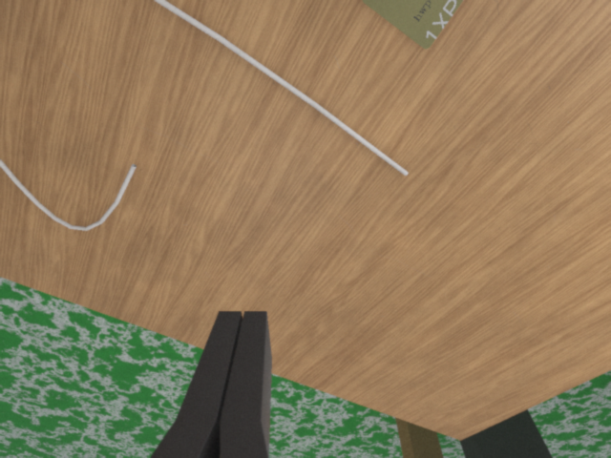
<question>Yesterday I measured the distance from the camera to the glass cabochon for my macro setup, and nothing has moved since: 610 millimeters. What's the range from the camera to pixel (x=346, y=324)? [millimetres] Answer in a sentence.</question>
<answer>The distance between the lens and pixel (x=346, y=324) is 374 millimetres.</answer>
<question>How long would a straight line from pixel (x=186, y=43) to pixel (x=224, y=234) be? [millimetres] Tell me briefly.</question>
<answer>Straight-line distance, pixel (x=186, y=43) to pixel (x=224, y=234): 156 millimetres.</answer>
